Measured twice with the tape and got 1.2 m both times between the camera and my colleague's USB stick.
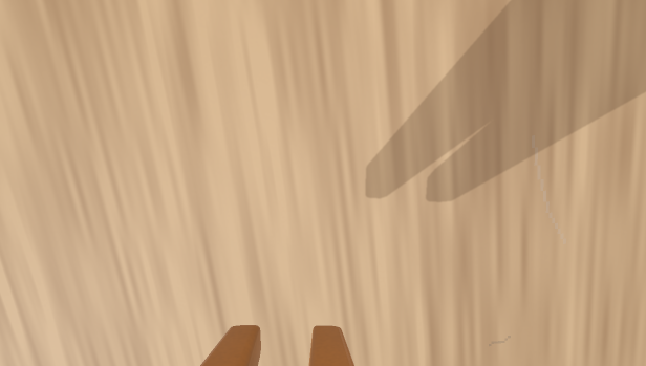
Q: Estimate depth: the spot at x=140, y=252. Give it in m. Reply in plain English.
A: Approximately 0.123 m.
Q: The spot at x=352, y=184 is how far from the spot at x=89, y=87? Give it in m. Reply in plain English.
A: That's roughly 0.062 m.
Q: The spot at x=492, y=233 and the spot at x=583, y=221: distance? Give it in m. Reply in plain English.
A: Approximately 0.021 m.
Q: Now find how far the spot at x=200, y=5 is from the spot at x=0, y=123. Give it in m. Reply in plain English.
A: 0.054 m
